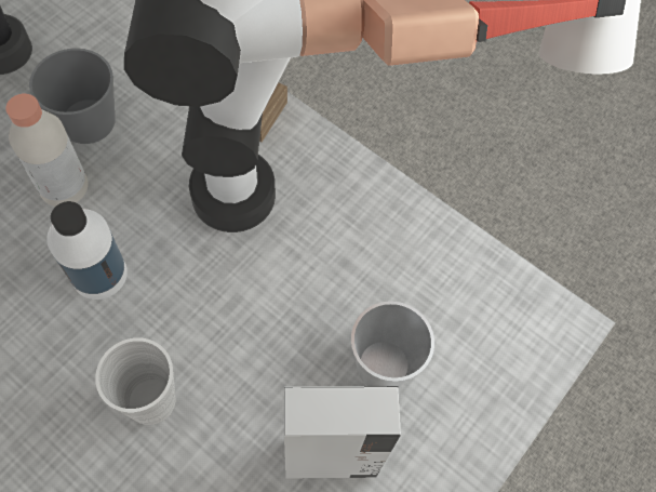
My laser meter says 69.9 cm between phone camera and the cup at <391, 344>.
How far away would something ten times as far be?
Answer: 699 cm
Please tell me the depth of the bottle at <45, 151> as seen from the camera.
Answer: ~66.9 cm
